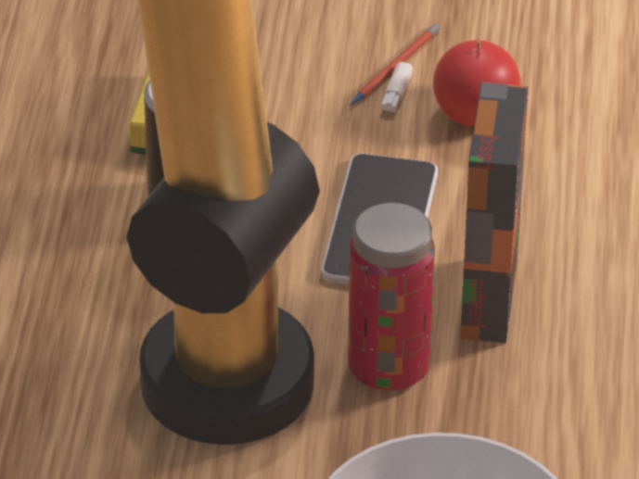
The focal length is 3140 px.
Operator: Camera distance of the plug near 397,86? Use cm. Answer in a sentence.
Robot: The z-distance from the camera to the plug near 397,86 is 259 centimetres.
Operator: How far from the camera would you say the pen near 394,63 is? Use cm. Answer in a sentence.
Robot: Seen from the camera, the pen near 394,63 lies at a depth of 262 centimetres.
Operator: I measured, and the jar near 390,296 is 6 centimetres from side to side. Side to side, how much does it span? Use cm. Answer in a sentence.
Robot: For the jar near 390,296, the width is 6 centimetres.
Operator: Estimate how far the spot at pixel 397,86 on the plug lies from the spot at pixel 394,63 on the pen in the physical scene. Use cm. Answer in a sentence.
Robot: Taking depth into account, the spot at pixel 394,63 on the pen and the spot at pixel 397,86 on the plug are 4 centimetres apart.
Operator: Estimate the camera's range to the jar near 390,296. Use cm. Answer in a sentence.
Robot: The range from the camera to the jar near 390,296 is 223 centimetres.
